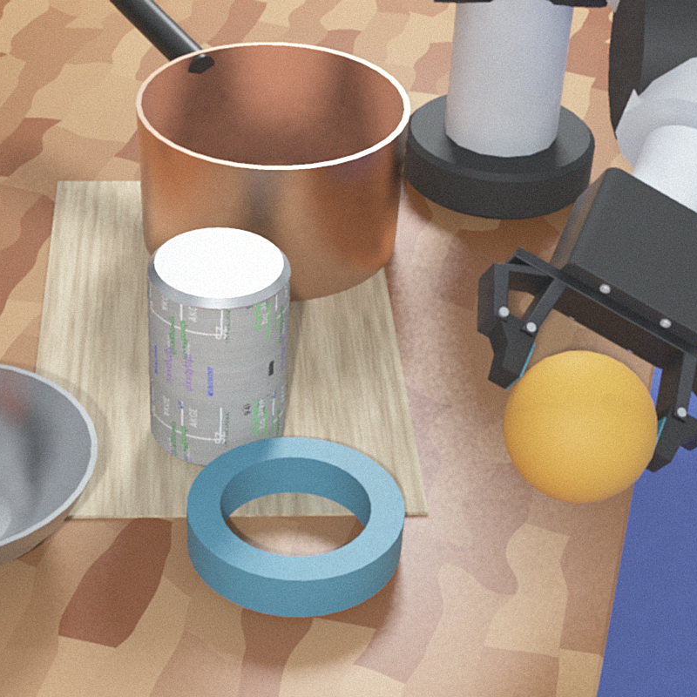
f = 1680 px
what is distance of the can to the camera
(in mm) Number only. 850
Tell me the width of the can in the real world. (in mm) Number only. 72
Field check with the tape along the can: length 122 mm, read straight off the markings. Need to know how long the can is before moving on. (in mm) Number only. 122
